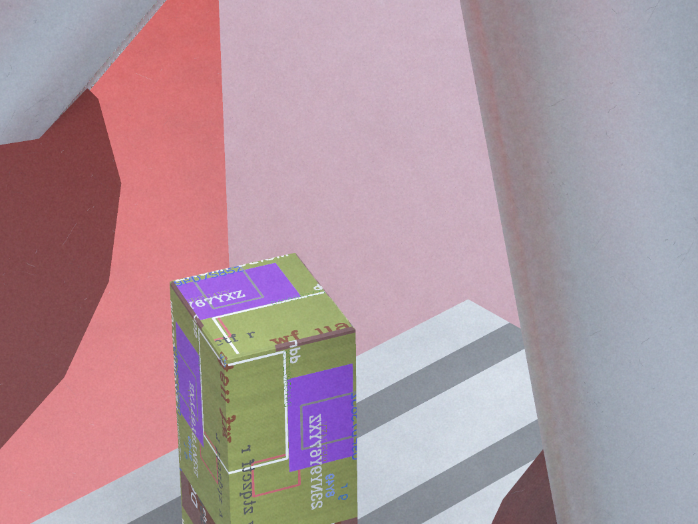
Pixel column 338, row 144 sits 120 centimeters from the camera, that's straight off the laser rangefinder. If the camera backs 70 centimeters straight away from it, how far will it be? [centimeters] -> 190 centimeters
